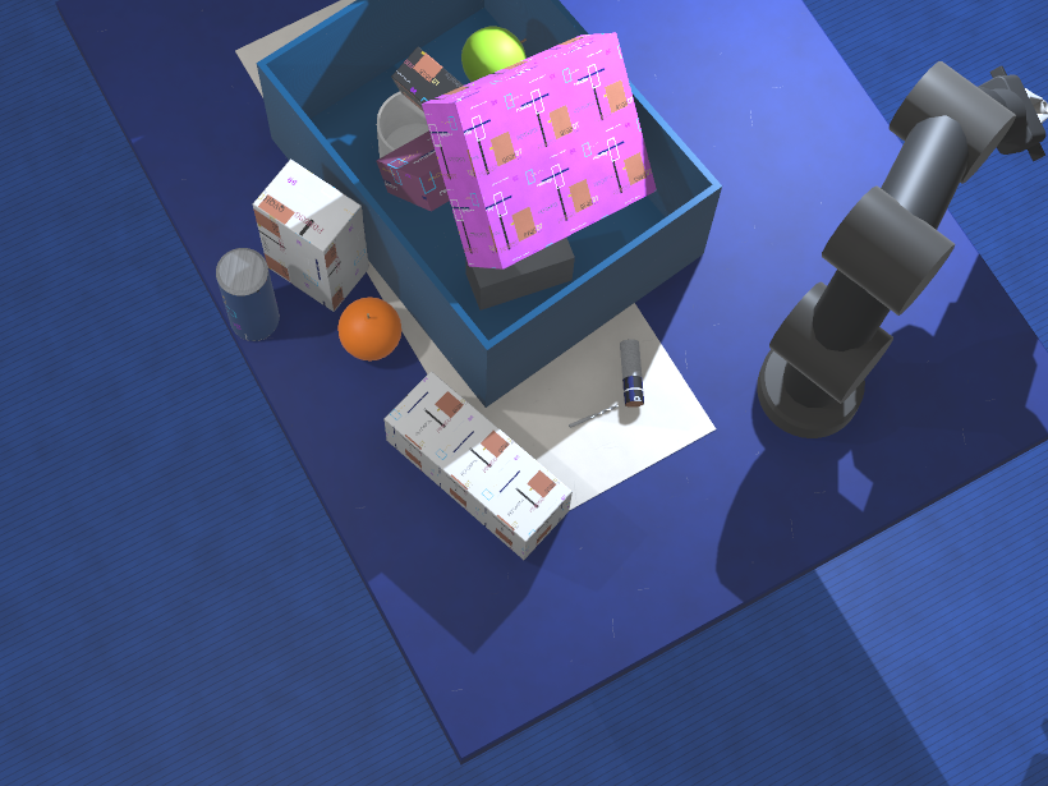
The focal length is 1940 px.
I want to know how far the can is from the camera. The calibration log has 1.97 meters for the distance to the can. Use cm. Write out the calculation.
Distance ≈ 197.0 cm (from the question)
Answer: 197.0 cm
